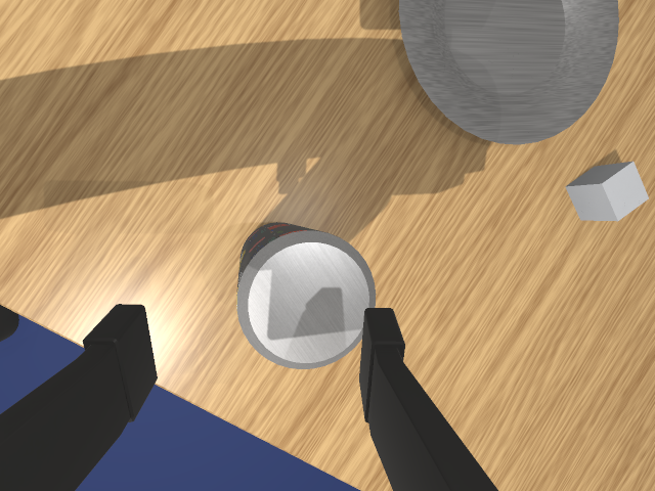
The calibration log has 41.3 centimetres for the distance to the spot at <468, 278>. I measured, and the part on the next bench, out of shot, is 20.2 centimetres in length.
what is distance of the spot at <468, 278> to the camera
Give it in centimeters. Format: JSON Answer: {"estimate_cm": 41.3}
